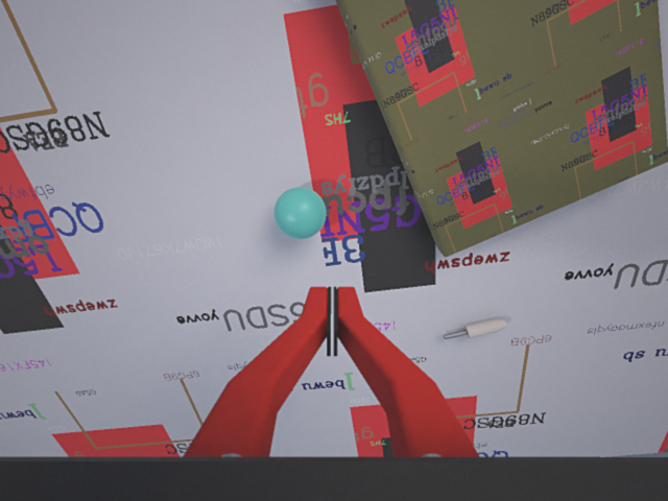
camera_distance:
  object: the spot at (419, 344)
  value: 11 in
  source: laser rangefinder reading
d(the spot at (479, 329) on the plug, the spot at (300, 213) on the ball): 7.4 in.
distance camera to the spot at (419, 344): 11 in.
